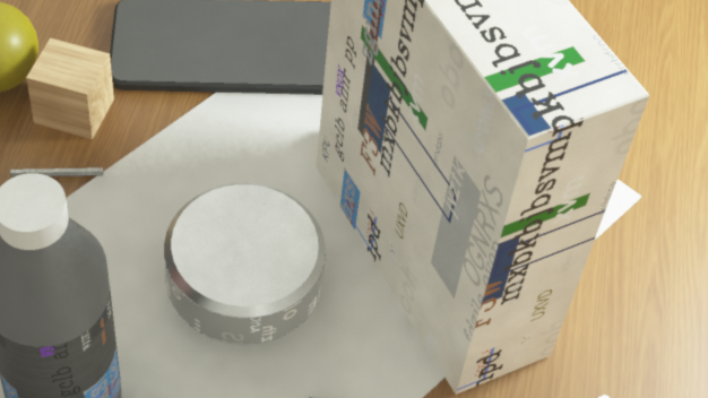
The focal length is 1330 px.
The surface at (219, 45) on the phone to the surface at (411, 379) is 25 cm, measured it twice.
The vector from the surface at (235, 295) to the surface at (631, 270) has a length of 22.6 cm.
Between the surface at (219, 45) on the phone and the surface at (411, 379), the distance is 25 cm.
